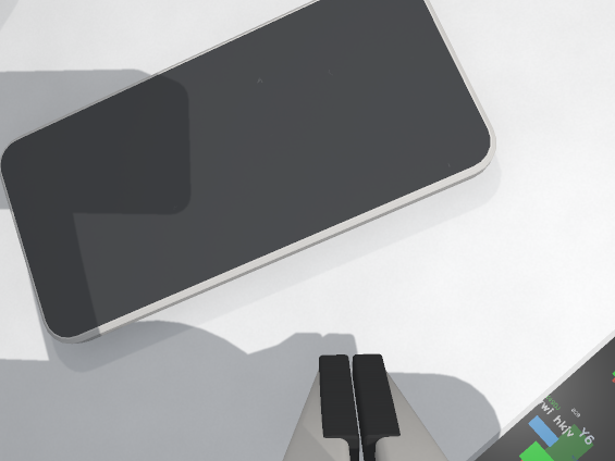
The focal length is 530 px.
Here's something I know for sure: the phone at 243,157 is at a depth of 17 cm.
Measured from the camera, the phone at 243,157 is 17 cm away.
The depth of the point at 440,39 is 16.6 cm.
